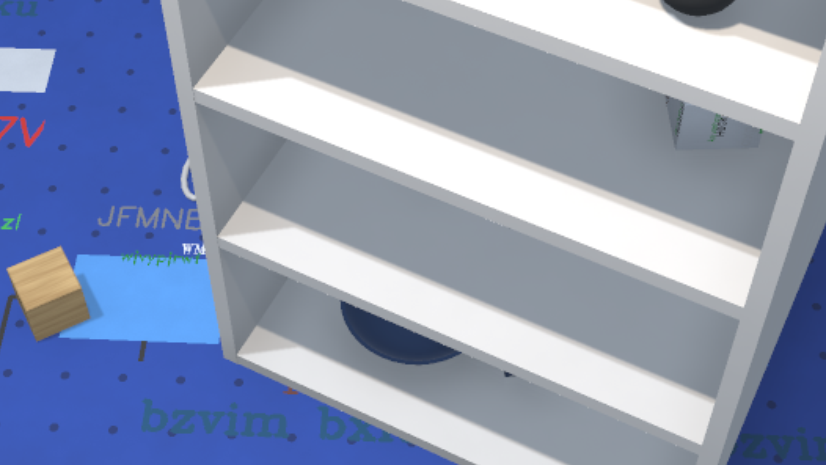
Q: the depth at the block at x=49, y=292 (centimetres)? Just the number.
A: 109.4
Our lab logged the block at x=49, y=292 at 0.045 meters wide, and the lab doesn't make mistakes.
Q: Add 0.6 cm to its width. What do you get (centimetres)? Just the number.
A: 5.1
